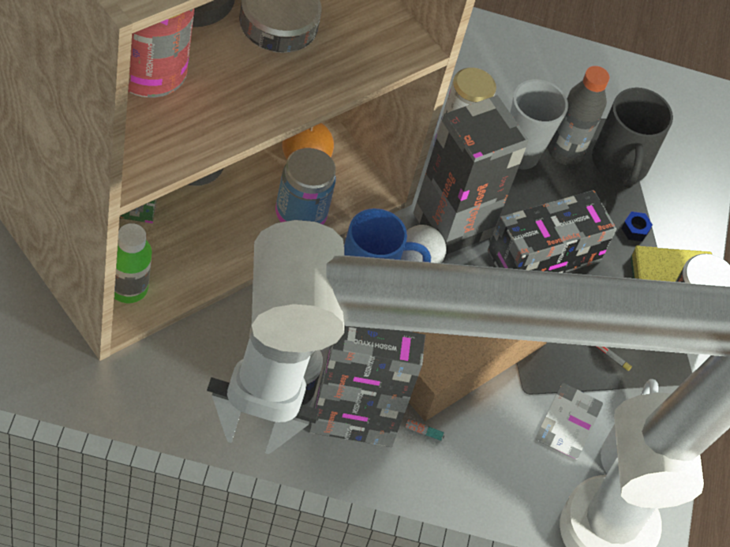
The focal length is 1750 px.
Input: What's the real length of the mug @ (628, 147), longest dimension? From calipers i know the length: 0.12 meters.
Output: 0.12 meters
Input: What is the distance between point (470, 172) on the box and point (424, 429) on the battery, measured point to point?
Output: ~0.29 meters
